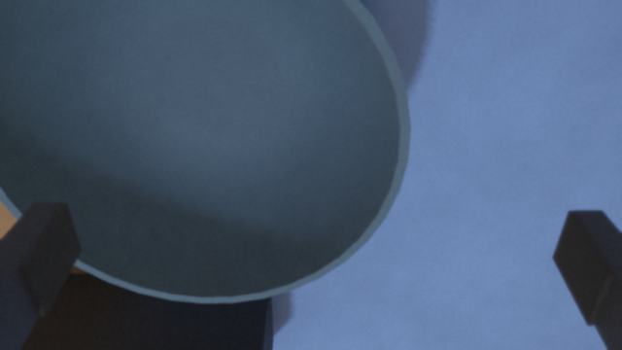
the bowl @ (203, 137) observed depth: 203 millimeters
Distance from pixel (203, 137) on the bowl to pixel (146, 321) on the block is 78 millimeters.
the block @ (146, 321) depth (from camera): 210 millimeters
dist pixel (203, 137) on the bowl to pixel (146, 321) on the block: 78 millimeters
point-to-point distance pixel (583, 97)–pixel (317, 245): 105 millimeters
